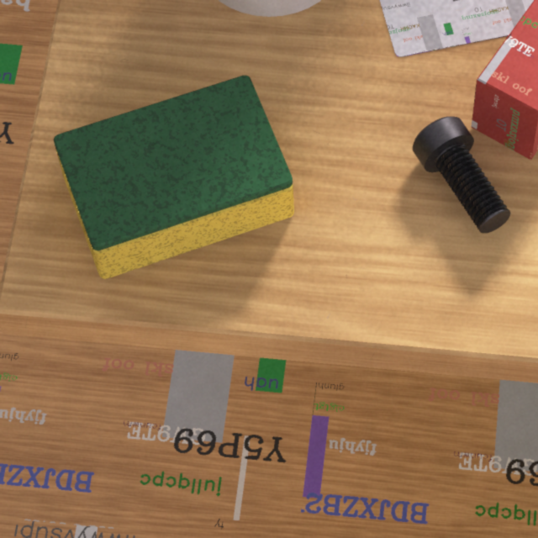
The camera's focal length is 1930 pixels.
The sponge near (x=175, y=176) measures 110 mm across.
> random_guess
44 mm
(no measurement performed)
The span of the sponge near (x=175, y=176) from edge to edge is 110 mm.
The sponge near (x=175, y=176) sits 995 mm from the camera.
